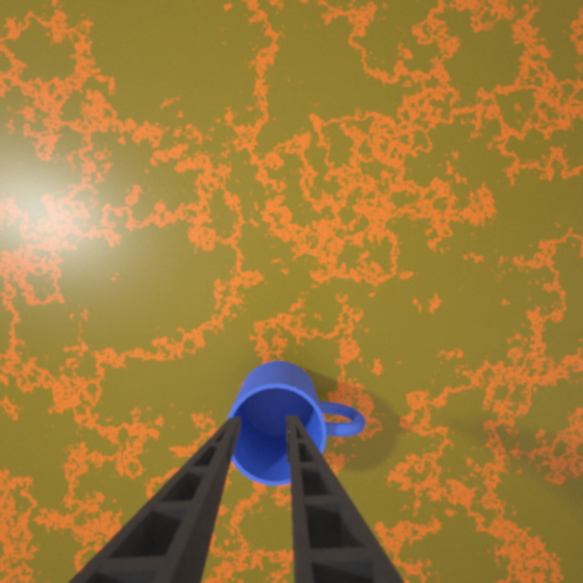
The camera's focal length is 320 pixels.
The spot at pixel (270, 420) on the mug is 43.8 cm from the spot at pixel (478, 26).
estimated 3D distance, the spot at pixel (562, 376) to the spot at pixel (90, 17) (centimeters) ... 58.1
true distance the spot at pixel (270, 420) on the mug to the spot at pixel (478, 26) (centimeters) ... 43.8
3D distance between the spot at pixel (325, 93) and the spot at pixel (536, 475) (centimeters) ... 43
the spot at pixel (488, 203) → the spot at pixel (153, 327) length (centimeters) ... 35
